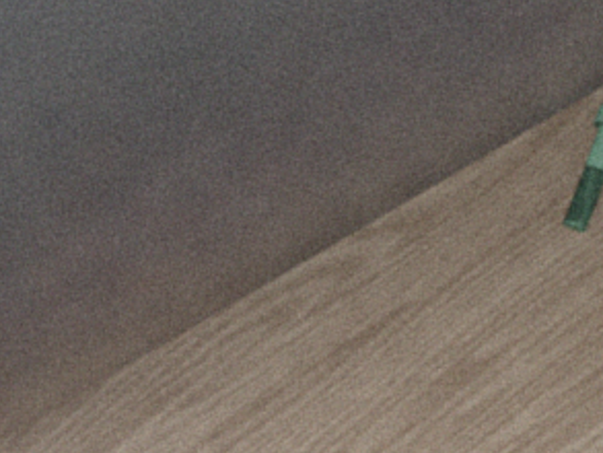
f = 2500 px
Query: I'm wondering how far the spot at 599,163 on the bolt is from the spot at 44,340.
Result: 26.1 centimetres
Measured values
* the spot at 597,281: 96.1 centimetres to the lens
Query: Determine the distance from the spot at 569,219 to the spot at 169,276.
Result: 20 centimetres
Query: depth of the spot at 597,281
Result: 96.1 centimetres
